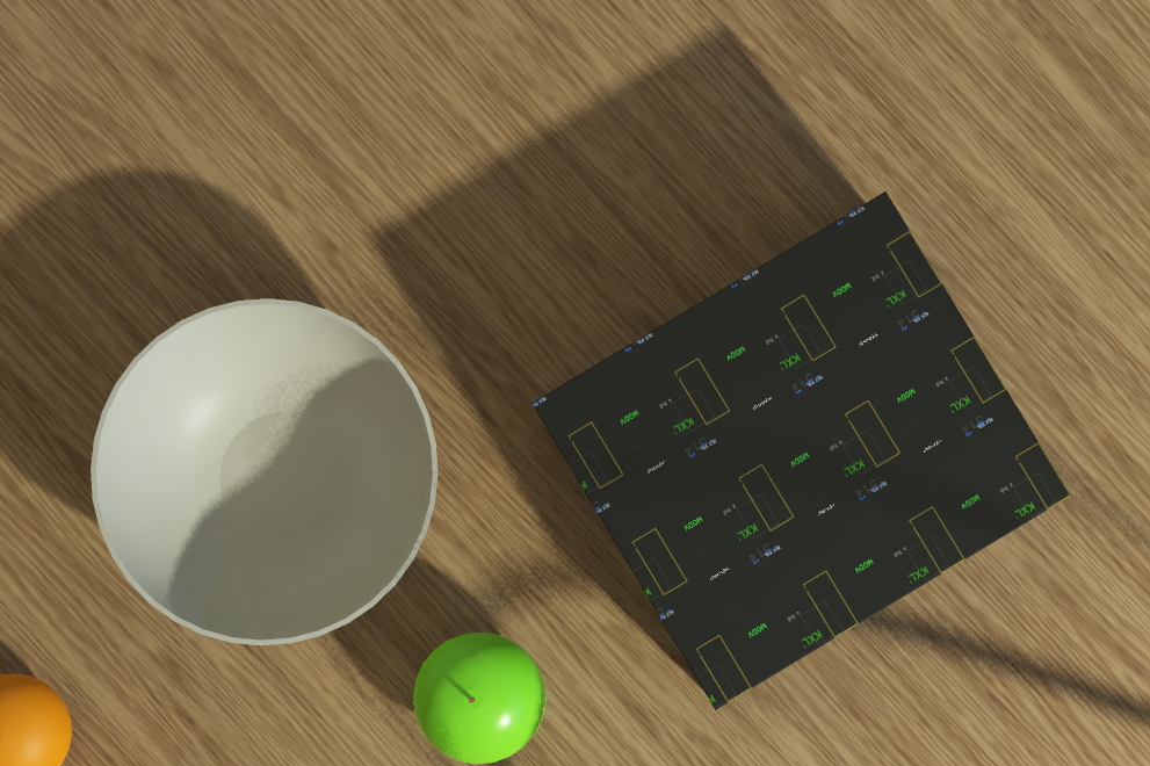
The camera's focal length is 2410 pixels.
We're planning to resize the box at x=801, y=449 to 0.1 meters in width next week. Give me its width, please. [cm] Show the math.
Distance from the camera ≈ 132.2 cm
Endpoints: (623, 556), (977, 344)
Span in the image = √((977 - 623)² + (556 - 344)²) = 413 px
Physical span = distance from the camera × span in the image / focal length = 132.2 × 413 / 2410 = 22.7 cm
